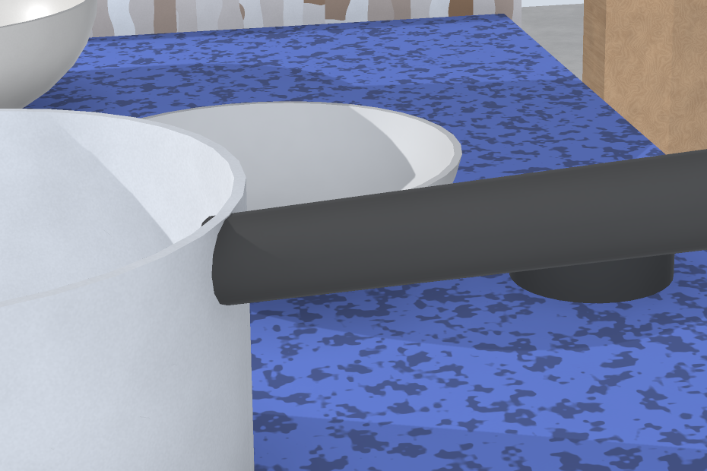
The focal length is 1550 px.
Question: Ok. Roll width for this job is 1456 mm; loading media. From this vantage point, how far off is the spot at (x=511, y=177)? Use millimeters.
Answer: About 349 mm.

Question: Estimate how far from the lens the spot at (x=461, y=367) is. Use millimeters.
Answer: About 510 mm.

